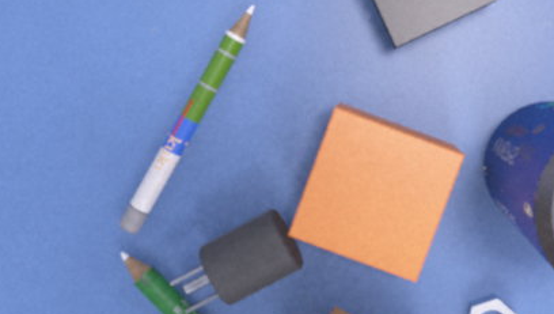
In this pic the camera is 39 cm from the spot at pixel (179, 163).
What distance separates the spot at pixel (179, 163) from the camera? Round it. 39 cm
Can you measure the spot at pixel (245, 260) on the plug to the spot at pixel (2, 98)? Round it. approximately 12 cm
